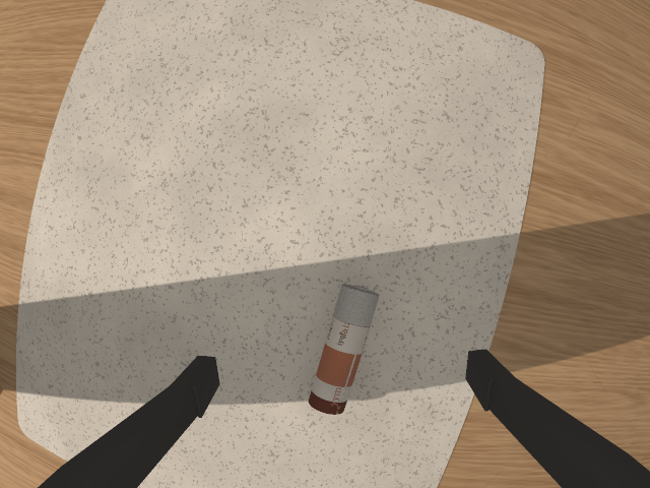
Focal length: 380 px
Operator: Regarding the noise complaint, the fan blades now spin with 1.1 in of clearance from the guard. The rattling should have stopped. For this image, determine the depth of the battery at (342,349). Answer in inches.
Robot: 7.5 in
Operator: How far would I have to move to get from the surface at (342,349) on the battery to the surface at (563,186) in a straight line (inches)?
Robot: 6.7 in
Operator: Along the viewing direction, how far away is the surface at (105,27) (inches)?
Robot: 8.5 in
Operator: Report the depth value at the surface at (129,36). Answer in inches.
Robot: 8.5 in
